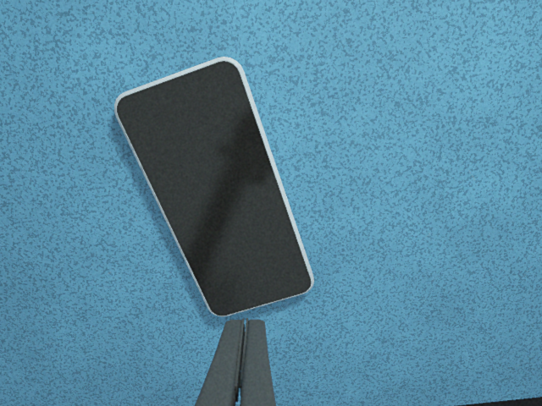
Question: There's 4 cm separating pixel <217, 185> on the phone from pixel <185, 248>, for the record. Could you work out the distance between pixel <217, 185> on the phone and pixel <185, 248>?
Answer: 4 cm

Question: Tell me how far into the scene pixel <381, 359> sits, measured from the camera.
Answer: 22.9 cm

